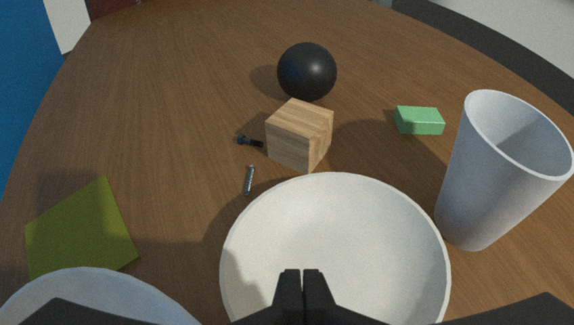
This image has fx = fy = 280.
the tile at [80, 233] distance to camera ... 192 mm
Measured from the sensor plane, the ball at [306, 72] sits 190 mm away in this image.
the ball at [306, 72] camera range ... 190 mm
